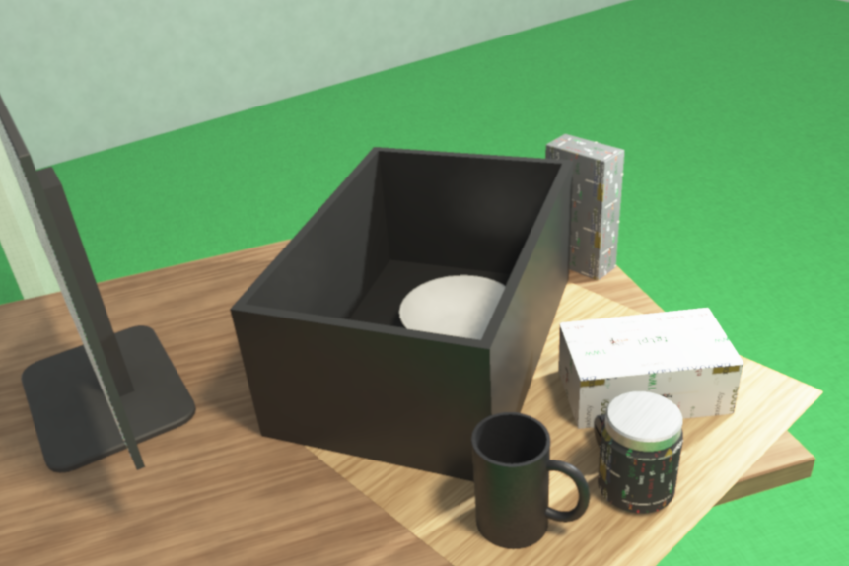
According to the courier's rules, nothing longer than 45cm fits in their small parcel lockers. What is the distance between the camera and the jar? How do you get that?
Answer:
True size ~ 6.9 cm
Edge pixels: (599, 448), (681, 456)
Apparent size = sqrt((681 - 599)**2 + (456 - 448)**2) = 82 px
Focal length ~ 820 px
Depth = focal length * true size / apparent size = 820 * 6.9 / 82 = 69.0 cm
